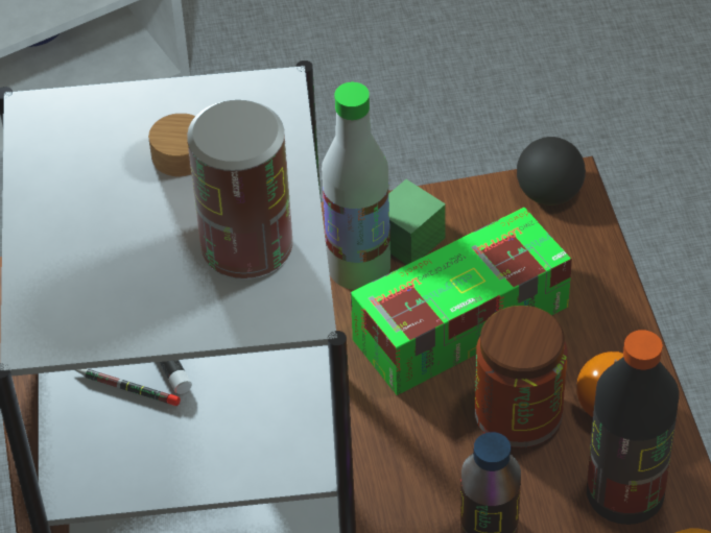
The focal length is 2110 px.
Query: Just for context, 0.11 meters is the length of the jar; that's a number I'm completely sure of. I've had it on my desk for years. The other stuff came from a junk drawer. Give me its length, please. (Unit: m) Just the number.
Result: 0.11
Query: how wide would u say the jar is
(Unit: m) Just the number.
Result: 0.07
